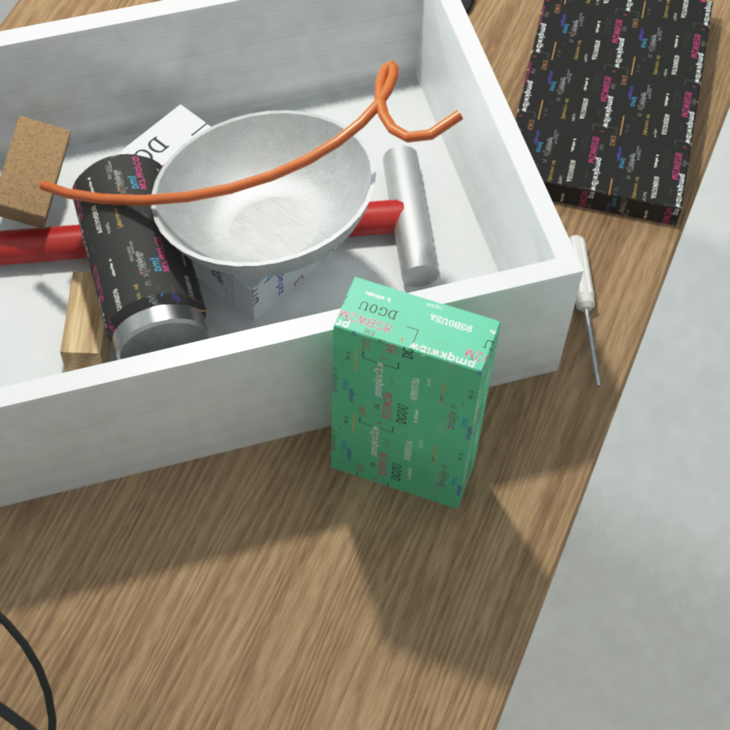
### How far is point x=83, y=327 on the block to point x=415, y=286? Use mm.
237

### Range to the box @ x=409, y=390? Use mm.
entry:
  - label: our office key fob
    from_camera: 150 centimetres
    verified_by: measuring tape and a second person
883

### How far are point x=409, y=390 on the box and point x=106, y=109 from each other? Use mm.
379

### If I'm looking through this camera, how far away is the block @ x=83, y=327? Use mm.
1013

